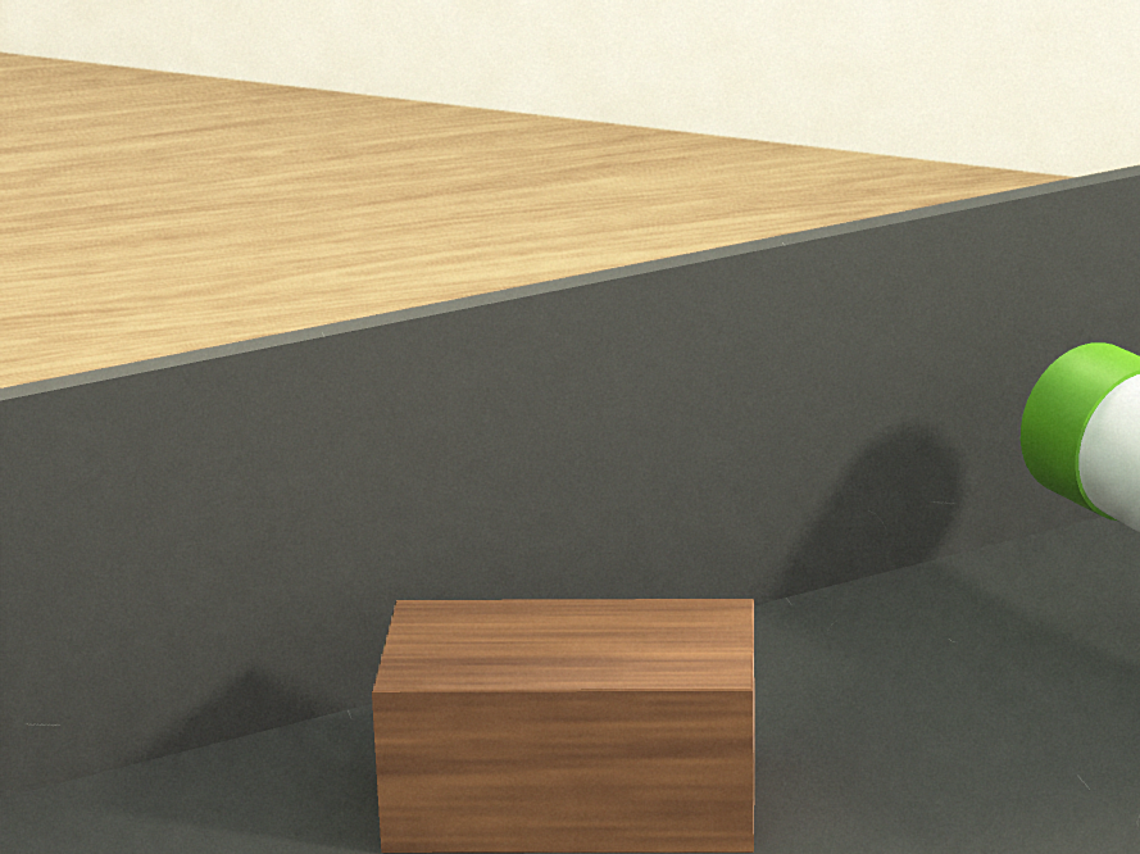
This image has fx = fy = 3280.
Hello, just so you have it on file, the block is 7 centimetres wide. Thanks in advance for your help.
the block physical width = 7 centimetres.
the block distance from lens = 60 centimetres.
